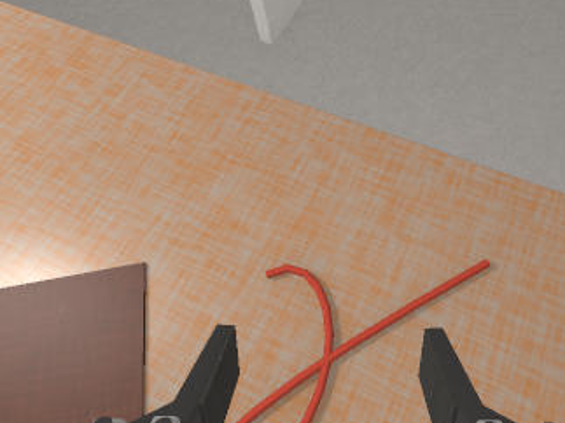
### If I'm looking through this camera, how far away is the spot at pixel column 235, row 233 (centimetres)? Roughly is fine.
The camera is 26 cm from the spot at pixel column 235, row 233.

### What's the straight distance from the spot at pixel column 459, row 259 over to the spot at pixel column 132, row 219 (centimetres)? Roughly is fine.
Approximately 22 cm.

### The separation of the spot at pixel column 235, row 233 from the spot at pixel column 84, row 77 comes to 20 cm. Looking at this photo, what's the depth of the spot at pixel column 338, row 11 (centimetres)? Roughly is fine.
171 cm from the camera.

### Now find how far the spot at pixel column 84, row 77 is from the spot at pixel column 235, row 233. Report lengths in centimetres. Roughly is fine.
Straight line: 20 cm.

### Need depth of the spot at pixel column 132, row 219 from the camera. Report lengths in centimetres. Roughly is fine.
28 cm from the camera.

